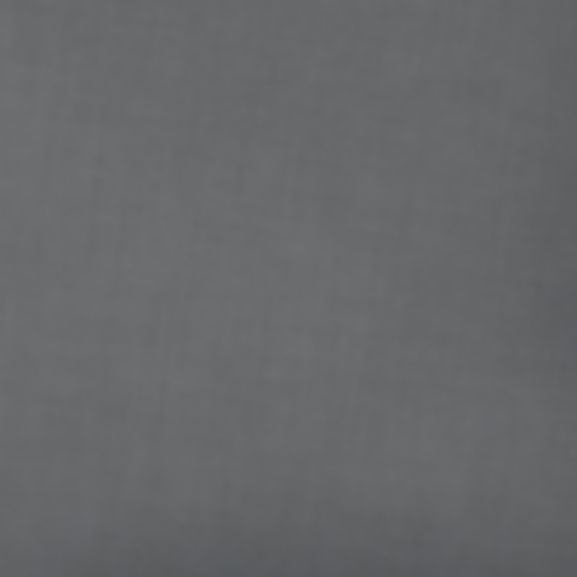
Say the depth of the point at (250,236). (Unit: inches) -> 3.8
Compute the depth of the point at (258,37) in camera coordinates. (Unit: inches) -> 3.7
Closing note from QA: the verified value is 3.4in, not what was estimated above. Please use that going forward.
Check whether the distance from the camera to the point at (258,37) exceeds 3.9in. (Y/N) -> N.
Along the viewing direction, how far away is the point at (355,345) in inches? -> 3.6
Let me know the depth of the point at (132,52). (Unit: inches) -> 3.4
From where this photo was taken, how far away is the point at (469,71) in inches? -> 3.4
